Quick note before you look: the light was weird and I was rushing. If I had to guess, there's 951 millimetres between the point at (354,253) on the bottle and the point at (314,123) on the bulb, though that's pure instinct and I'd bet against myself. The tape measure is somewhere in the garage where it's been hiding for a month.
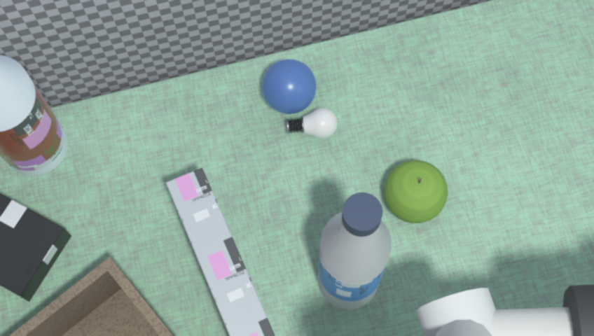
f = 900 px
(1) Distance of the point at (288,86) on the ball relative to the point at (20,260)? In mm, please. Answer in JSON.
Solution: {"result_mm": 311}
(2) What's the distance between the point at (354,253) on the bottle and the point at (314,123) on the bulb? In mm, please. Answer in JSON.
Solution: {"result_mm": 226}
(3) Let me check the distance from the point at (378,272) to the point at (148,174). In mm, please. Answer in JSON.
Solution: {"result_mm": 290}
